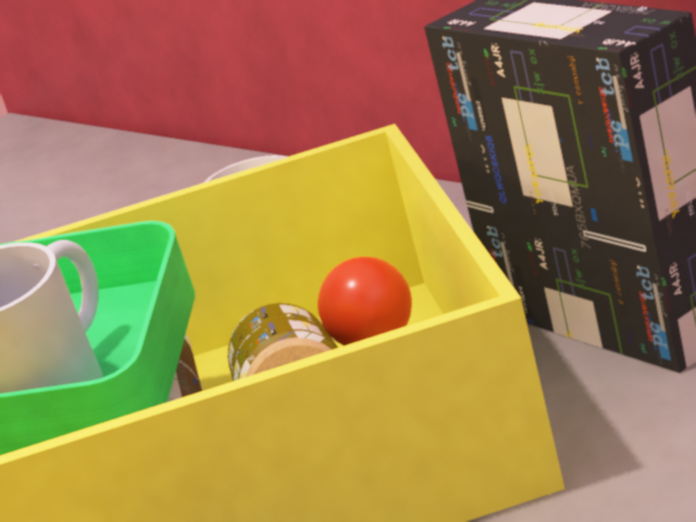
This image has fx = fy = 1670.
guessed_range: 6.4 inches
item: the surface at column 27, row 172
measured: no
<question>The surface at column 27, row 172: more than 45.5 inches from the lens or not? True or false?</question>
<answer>true</answer>
